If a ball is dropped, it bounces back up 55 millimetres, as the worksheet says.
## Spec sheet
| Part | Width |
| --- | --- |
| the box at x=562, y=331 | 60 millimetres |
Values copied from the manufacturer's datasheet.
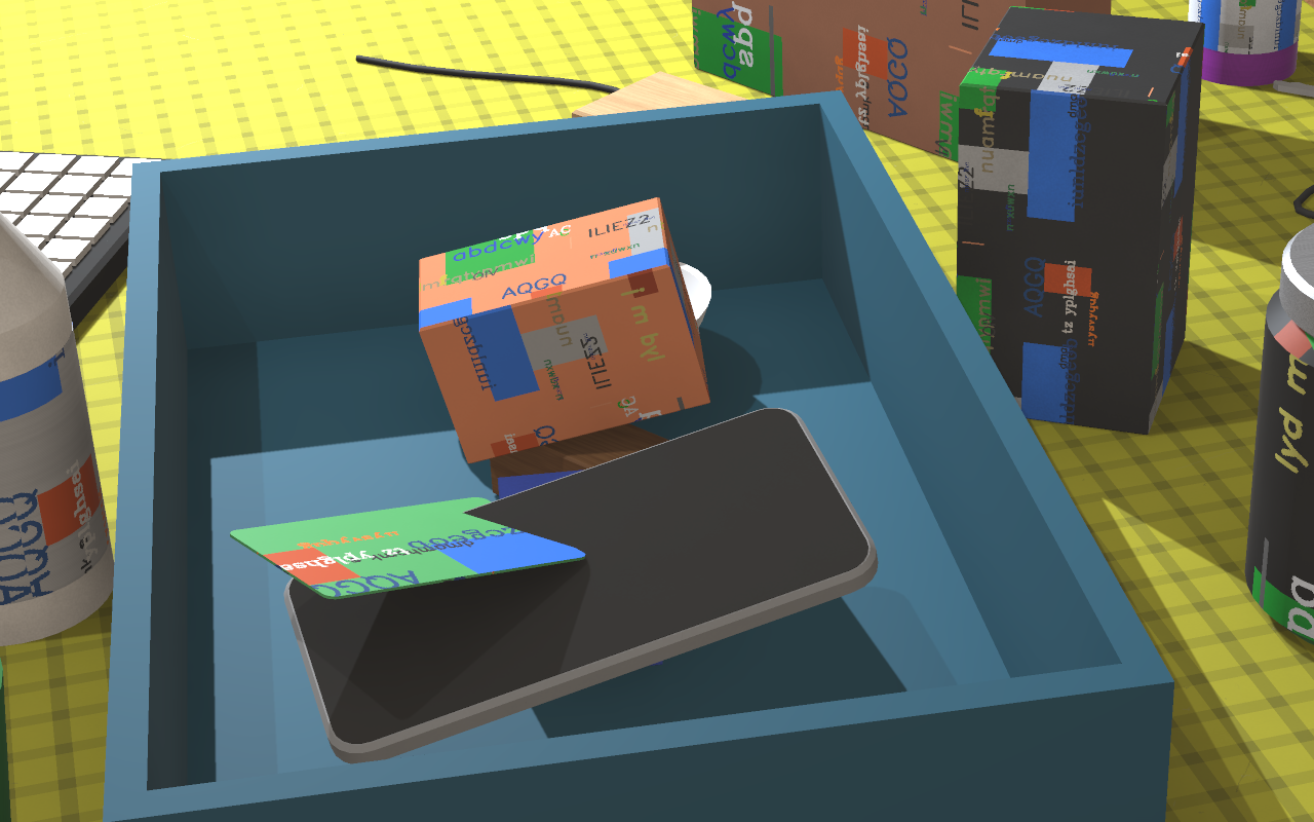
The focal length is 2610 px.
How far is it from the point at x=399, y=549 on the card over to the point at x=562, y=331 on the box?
Approximately 83 millimetres.
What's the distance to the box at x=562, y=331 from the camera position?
Approximately 586 millimetres.
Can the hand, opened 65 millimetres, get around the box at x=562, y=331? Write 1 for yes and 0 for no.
1
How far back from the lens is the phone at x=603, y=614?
Approximately 521 millimetres.
